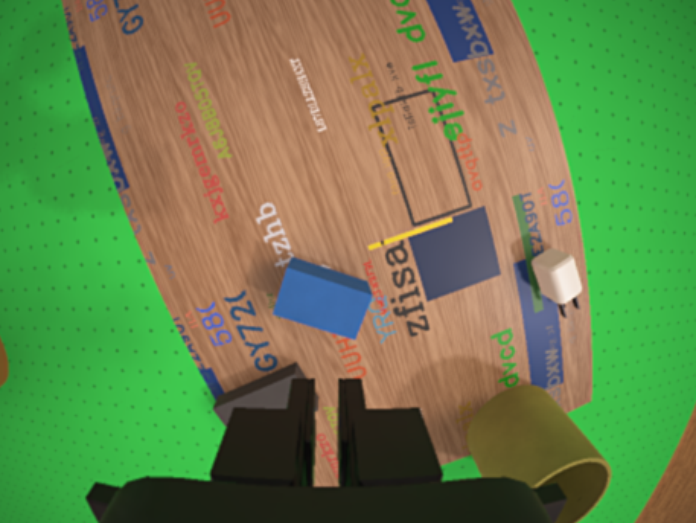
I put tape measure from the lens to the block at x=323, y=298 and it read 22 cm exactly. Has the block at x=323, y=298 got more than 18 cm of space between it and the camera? Yes.
